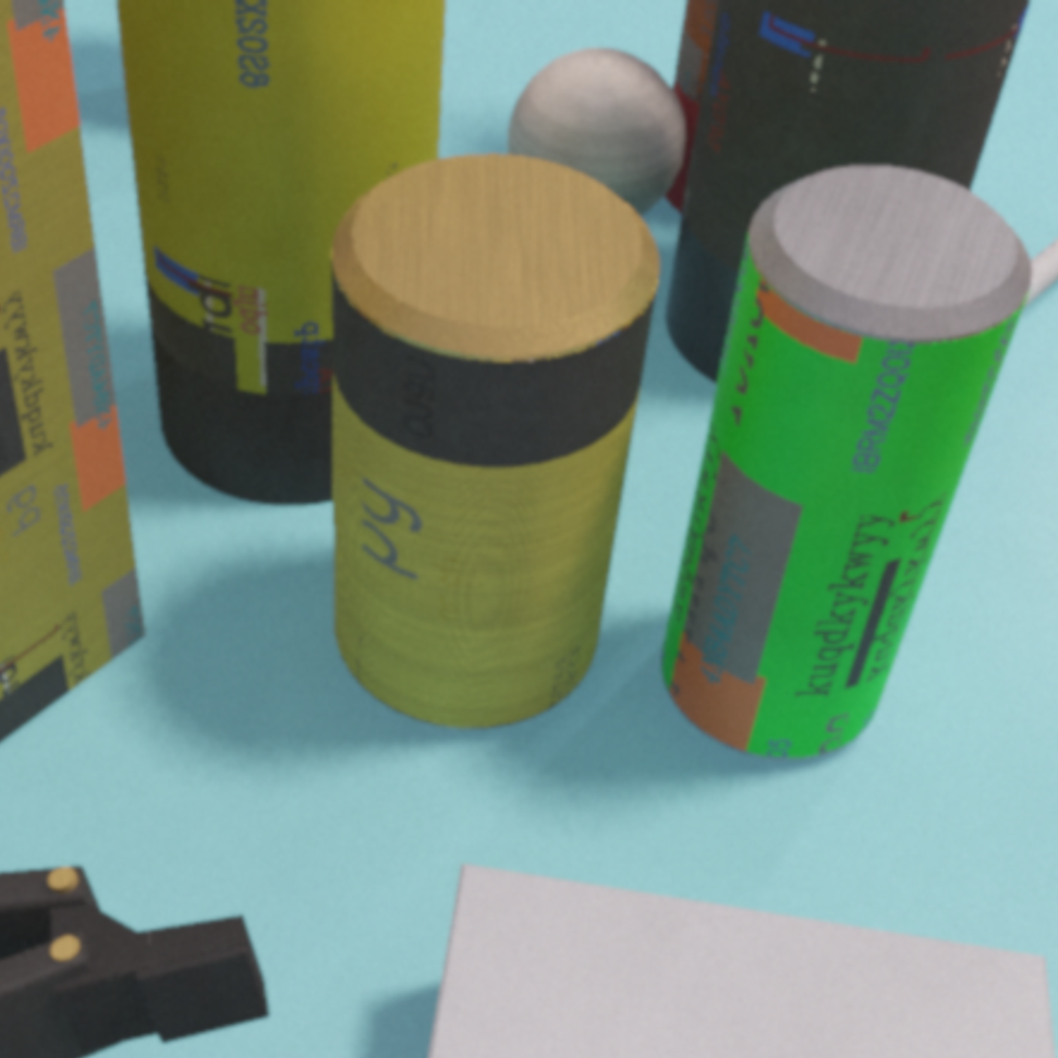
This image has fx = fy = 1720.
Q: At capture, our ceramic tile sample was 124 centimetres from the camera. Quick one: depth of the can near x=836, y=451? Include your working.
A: Physical size ≈ 5.2 cm
Edge pixels: (711, 418), (952, 505)
Size in the image = sqrt((952 - 711)^2 + (505 - 418)^2) = 256 px
Depth = focal length * physical size / size in the image = 1720 * 5.2 / 256 = 34.9 cm
